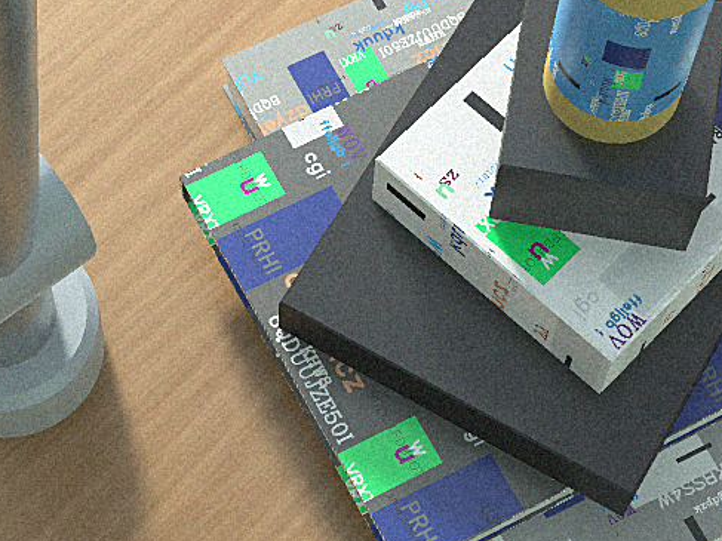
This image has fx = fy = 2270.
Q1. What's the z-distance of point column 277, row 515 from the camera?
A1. 802 mm.

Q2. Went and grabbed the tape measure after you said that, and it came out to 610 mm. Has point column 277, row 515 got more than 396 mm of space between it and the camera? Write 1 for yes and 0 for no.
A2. 1

